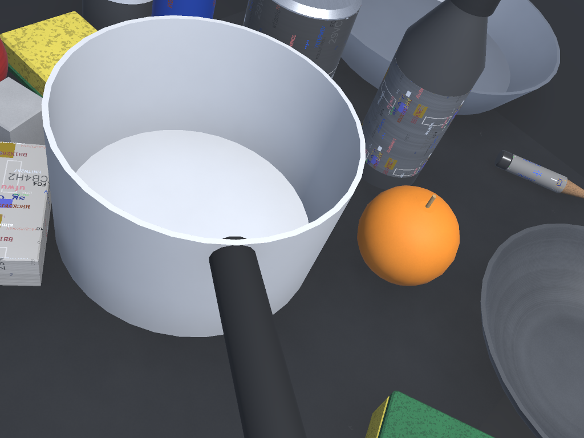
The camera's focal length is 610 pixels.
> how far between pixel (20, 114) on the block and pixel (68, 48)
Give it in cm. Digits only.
8.2
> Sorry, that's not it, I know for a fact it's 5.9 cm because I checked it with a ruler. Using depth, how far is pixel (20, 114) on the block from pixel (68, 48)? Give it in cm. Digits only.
5.9
